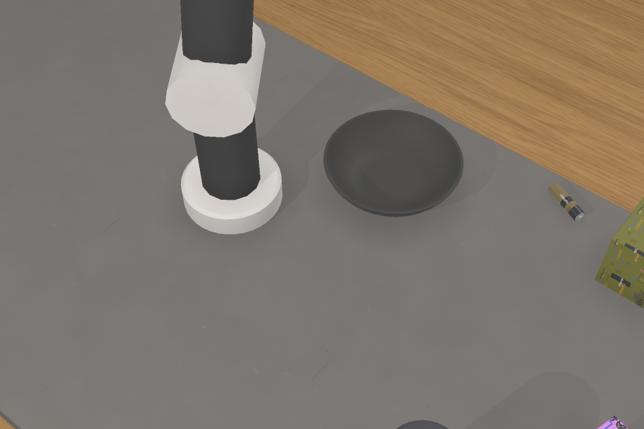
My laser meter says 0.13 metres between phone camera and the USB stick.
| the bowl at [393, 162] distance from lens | 1.043 metres |
